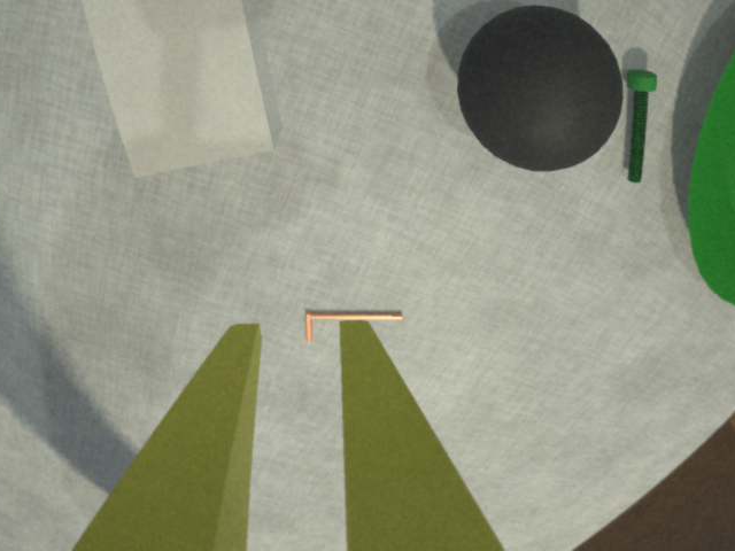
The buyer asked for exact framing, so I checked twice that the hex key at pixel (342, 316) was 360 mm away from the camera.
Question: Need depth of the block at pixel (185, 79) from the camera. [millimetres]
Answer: 225 mm from the camera.

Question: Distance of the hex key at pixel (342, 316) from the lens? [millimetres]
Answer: The camera is 360 mm from the hex key at pixel (342, 316).

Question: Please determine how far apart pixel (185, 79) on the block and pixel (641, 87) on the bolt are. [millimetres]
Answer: Straight line: 259 mm.

